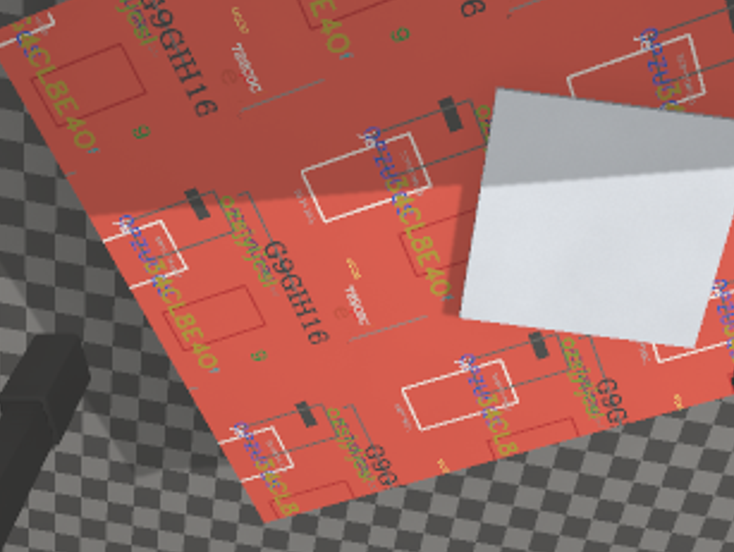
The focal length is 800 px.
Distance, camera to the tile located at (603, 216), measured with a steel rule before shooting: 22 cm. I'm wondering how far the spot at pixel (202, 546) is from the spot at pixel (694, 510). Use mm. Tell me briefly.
191mm
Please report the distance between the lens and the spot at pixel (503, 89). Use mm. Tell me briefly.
207mm from the camera.
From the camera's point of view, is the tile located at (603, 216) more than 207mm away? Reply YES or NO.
YES
